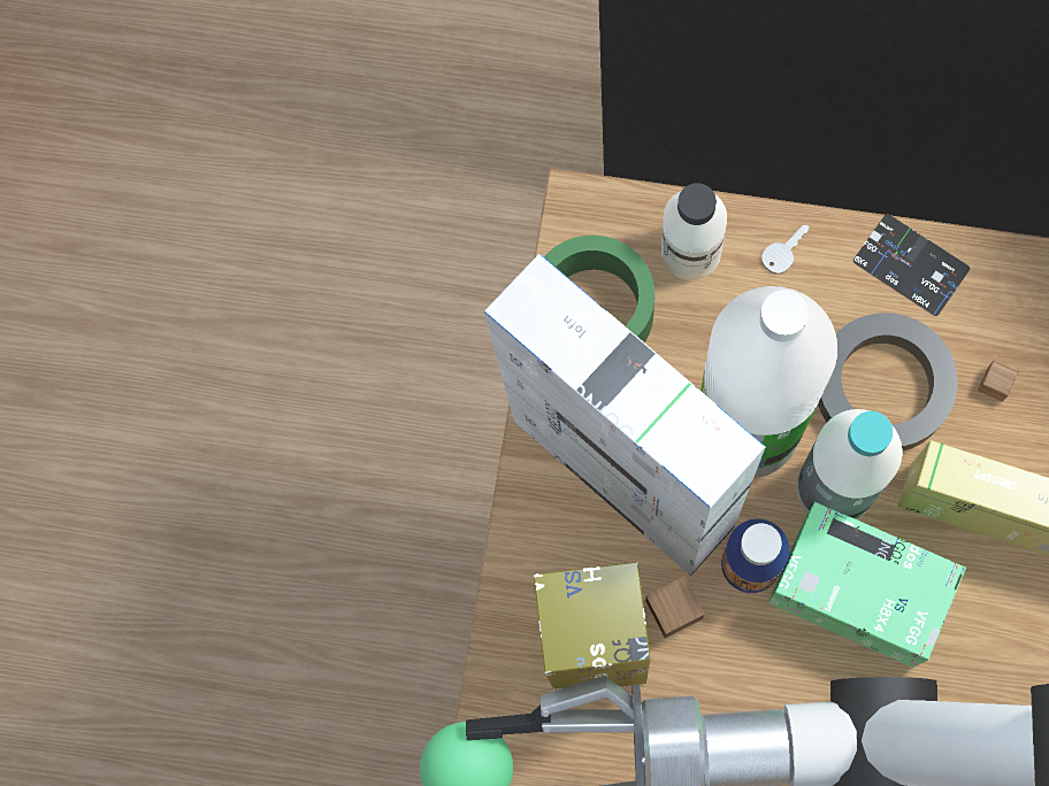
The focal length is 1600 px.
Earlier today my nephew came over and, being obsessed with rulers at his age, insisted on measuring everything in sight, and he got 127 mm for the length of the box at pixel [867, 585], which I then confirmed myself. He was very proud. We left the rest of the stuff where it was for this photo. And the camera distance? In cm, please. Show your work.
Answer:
Actual size = 12.7 cm, as given
Opposite edges: (791, 552), (943, 619)
Apparent size = √((943 − 791)² + (619 − 552)²) = 166 px
Depth = focal length × actual size ÷ apparent size = 1600 × 12.7 ÷ 166 = 122.4 cm
